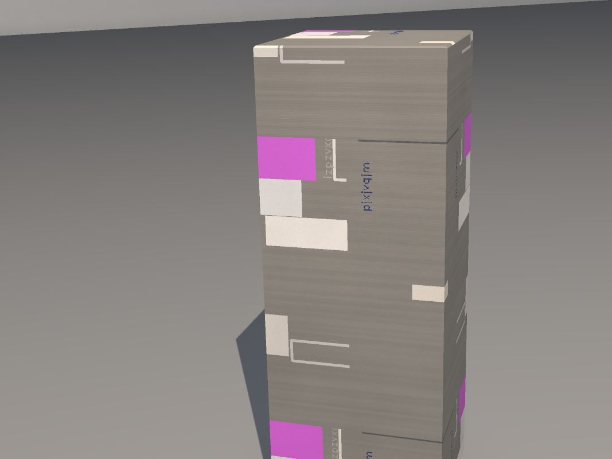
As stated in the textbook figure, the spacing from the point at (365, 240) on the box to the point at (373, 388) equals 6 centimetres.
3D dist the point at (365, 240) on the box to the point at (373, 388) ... 6 centimetres
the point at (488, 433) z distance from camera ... 45 centimetres
